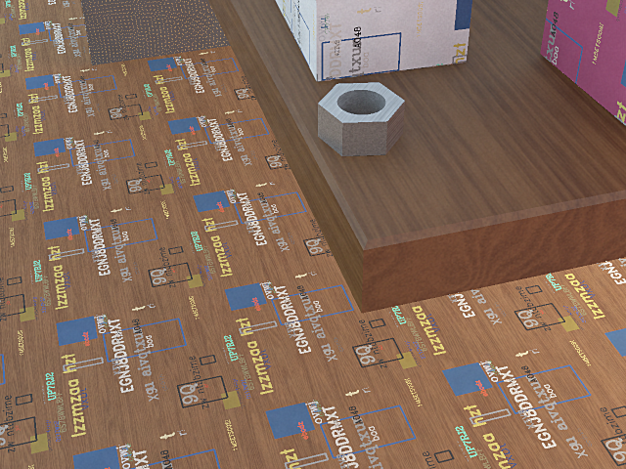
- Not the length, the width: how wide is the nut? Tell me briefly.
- 0.029 meters, roughly.
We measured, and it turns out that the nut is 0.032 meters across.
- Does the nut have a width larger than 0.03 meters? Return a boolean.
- True
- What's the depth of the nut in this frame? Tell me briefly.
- 0.35 meters from the camera.
